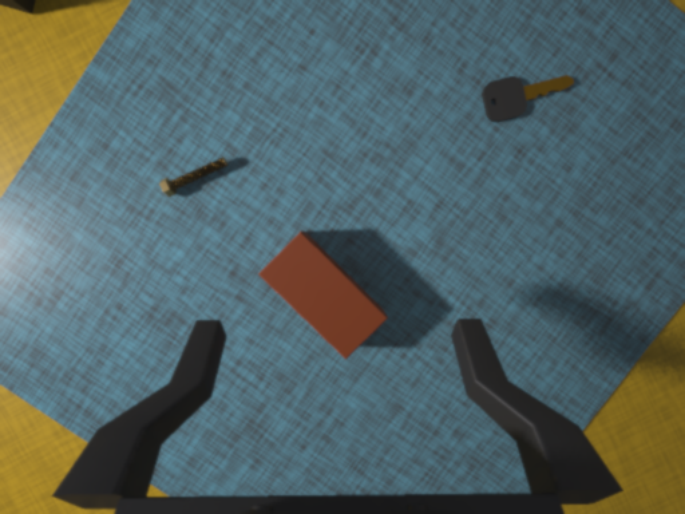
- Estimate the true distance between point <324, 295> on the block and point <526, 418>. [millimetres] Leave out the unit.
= 114
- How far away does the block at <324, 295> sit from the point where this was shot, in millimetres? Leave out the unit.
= 194
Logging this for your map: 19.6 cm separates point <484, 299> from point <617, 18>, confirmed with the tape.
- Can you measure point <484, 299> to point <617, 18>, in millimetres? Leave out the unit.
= 196
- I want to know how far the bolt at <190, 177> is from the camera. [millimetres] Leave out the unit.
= 222
